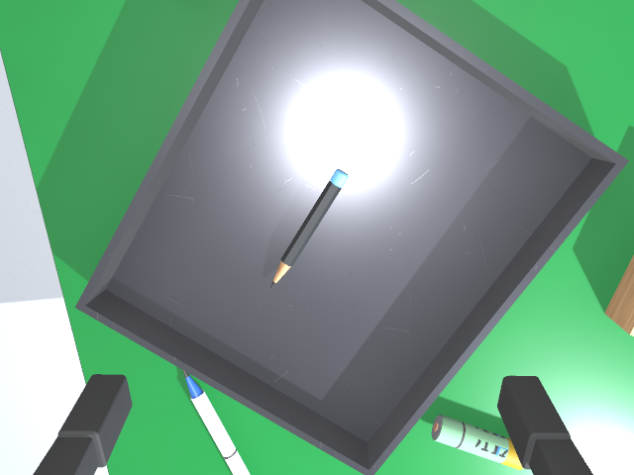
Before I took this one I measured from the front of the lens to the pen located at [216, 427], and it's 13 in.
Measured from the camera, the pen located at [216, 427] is 13 in away.
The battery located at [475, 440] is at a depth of 12.4 in.
